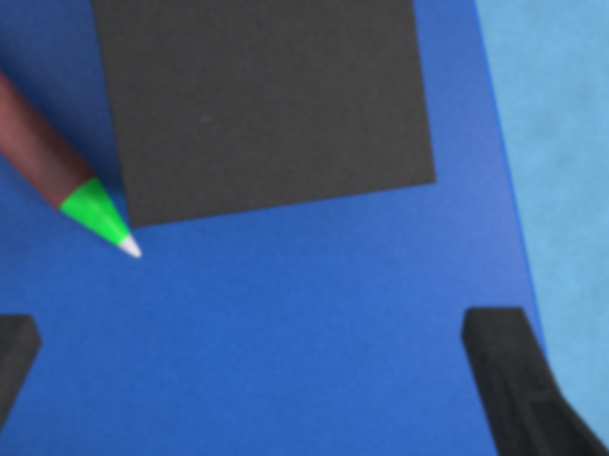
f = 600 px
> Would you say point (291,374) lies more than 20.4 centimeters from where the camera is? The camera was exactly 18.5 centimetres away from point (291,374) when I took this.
no
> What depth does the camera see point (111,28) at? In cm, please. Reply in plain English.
The distance between the lens and point (111,28) is 12.2 centimeters.
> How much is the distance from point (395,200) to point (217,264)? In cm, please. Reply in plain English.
Measured point to point, point (395,200) and point (217,264) are 5.6 centimeters apart.
